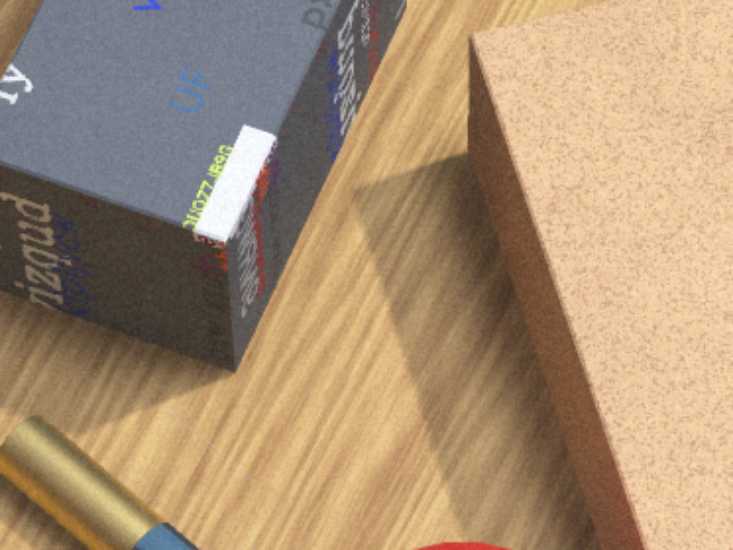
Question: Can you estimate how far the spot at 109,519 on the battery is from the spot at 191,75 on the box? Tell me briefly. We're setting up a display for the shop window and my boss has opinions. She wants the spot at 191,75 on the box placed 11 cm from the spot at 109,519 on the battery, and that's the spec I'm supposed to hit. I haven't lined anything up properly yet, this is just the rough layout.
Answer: That's roughly 11.5 cm.

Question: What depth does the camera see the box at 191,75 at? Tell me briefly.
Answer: Maybe 120 cm.

